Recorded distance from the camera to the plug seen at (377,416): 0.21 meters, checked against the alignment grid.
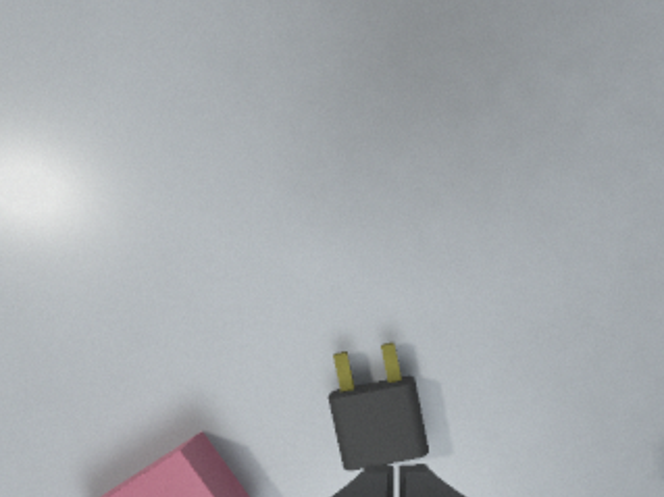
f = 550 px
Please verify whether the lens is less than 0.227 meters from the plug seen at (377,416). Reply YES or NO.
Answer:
YES.
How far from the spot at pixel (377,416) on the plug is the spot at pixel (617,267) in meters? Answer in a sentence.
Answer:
It comes to 0.115 meters.
